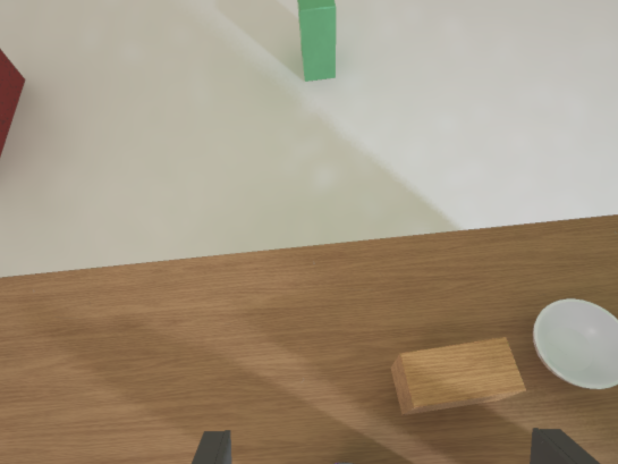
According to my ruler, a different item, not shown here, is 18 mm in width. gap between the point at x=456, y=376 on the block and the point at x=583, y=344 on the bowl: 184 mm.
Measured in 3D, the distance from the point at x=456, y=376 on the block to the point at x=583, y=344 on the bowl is 184 mm.
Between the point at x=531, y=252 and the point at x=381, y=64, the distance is 1315 mm.
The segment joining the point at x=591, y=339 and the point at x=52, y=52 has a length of 2195 mm.
